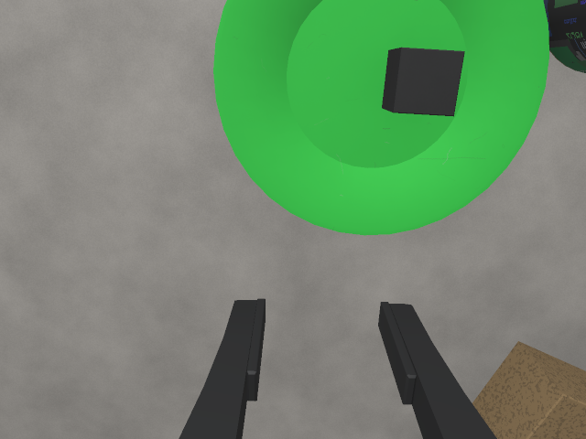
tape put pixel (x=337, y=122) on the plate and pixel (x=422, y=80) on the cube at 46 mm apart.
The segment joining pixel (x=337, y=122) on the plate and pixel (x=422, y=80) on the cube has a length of 46 mm.
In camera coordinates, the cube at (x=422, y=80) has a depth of 185 mm.
